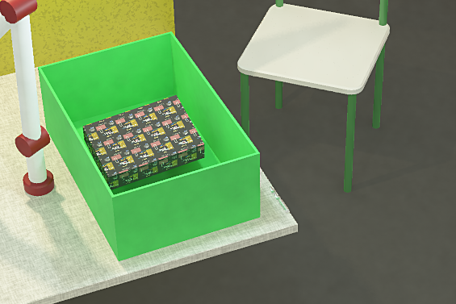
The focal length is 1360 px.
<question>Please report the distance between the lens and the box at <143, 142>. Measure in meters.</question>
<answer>about 3.7 m</answer>
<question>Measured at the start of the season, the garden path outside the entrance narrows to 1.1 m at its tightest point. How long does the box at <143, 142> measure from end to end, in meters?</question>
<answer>about 0.3 m</answer>
